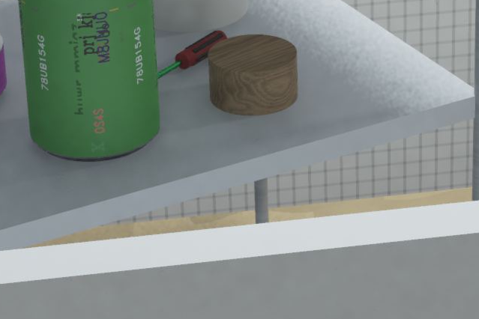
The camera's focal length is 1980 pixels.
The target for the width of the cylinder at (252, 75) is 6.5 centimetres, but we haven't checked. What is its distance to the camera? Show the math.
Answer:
Actual size ≈ 5.1 cm
Edge pixels: (209, 76), (297, 74)
Apparent size = sqrt((297 - 209)^2 + (76 - 74)^2) = 88 px
Depth = focal length * actual size / apparent size = 1980 * 5.1 / 88 = 114.8 cm
